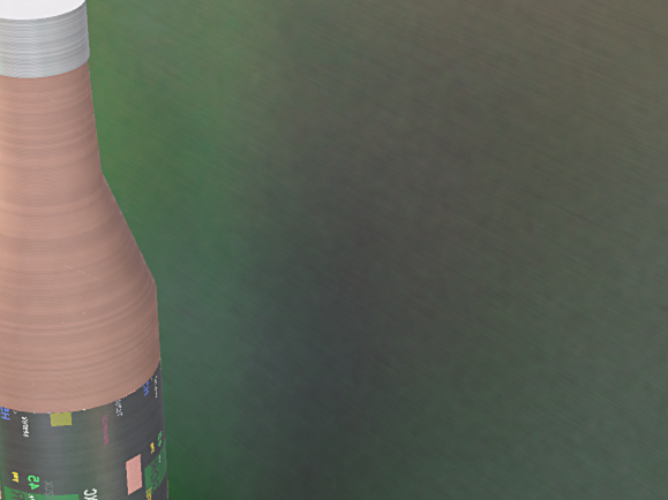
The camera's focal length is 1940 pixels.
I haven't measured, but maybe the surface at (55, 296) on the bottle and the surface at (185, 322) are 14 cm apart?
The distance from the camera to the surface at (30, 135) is 53.5 cm.
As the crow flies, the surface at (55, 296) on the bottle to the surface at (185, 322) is 10.2 cm.
